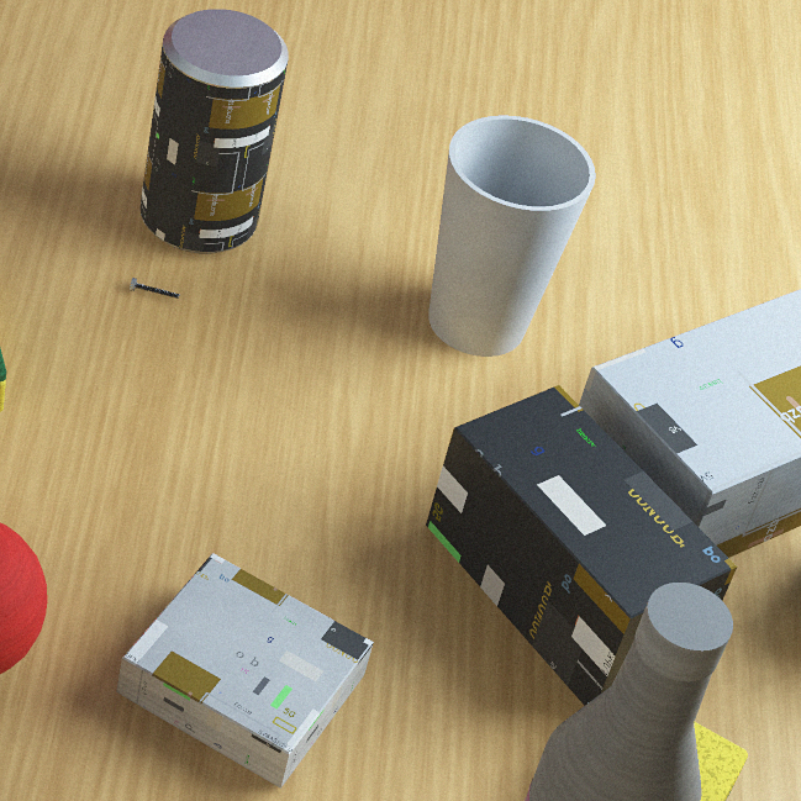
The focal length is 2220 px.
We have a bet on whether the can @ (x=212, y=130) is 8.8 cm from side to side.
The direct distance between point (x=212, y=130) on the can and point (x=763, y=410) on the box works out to 31.3 cm.
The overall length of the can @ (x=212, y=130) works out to 13.3 cm.
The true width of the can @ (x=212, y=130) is 6.4 cm.
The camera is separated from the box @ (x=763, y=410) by 109 cm.
